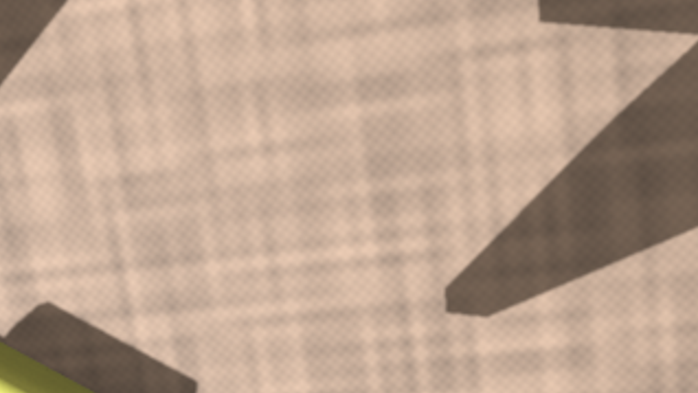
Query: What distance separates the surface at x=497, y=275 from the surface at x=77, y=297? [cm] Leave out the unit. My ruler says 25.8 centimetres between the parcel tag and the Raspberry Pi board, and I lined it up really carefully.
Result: 8.7
